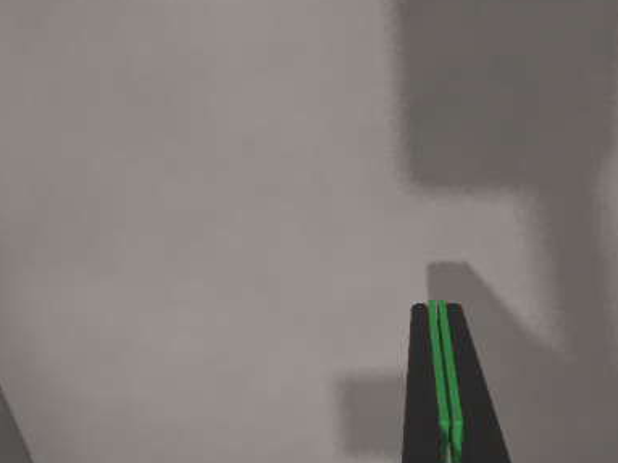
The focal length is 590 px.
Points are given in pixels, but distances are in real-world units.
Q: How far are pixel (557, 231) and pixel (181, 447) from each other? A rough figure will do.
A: 12 cm
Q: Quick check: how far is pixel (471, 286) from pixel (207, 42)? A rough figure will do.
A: 9 cm
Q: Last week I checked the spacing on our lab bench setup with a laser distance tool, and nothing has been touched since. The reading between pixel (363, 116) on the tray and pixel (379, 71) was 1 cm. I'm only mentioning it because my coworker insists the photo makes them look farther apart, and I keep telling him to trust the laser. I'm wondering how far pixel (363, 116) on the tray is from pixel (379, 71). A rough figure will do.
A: 1 cm
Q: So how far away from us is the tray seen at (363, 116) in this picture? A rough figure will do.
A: 12 cm
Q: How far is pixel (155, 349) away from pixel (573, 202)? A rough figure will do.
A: 11 cm
